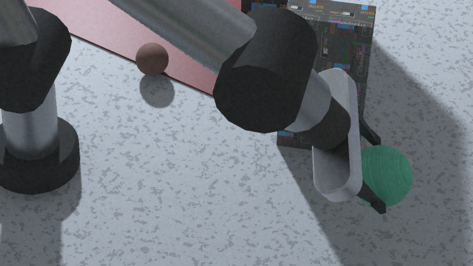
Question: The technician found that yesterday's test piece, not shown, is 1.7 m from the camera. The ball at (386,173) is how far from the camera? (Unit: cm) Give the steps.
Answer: Physical span ≈ 6.0 cm
Edge pixels: (367, 148), (406, 194)
Span in pixels = √((406 - 367)² + (194 - 148)²) = 60 px
Focal length ≈ 1290 px
Depth = focal length × physical span / span in pixels = 1290 × 6.0 / 60 = 129.0 cm
